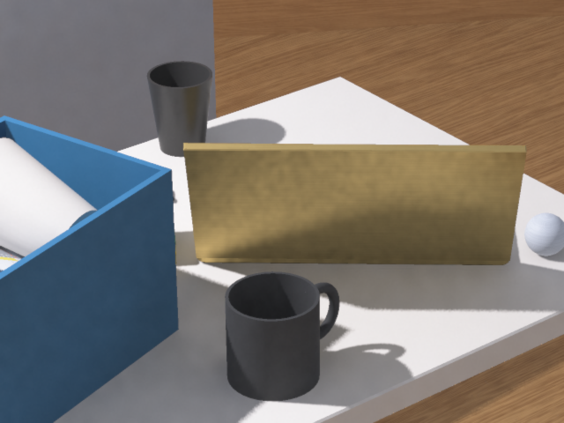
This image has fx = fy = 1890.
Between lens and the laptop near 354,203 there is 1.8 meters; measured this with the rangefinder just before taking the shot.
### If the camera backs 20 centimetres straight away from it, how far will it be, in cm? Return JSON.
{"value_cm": 200}

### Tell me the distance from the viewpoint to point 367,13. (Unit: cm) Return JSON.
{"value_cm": 467}

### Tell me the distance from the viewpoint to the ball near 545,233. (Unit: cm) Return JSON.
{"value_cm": 188}

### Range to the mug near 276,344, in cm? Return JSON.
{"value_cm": 166}

